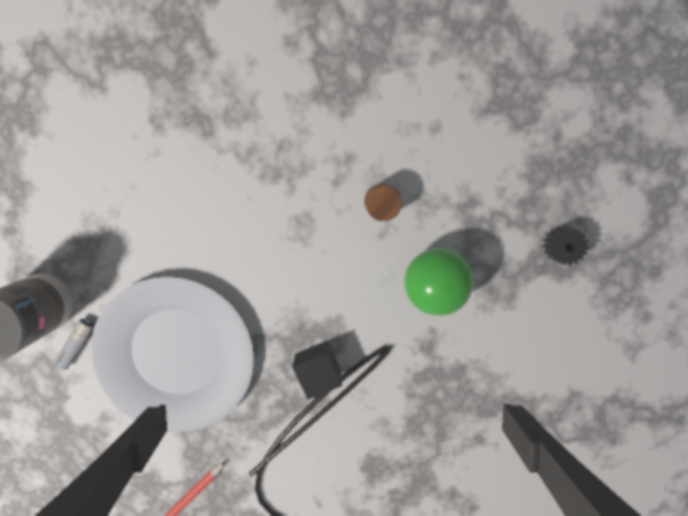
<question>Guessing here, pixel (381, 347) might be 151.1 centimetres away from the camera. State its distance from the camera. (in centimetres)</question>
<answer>I'd say 47.9 centimetres.</answer>
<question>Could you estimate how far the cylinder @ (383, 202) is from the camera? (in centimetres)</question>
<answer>43.1 centimetres.</answer>
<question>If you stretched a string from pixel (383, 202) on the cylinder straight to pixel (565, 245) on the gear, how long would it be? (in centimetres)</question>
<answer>Roughly 15.7 centimetres.</answer>
